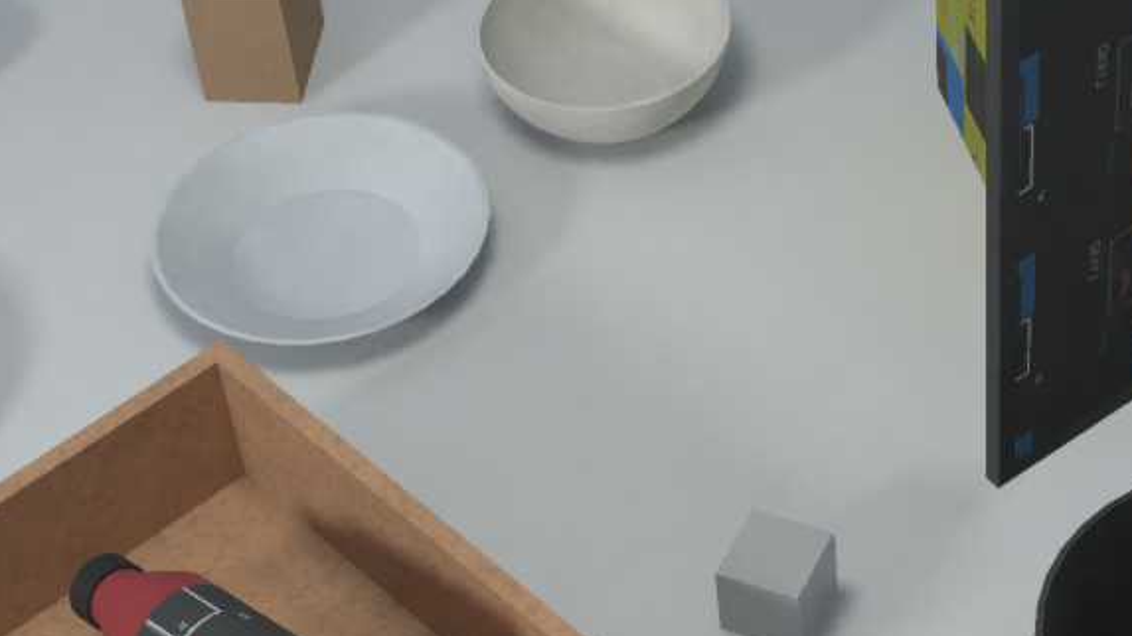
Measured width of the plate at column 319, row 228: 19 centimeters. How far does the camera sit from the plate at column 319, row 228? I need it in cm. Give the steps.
True size = 19.0 cm (from the question)
Edge pixels: (153, 227), (486, 227)
Apparent size = 486 - 153 = 333 px
Focal length ≈ 3040 px
Distance = focal length · true size / apparent size = 3040 · 19.0 / 333 = 173.5 cm
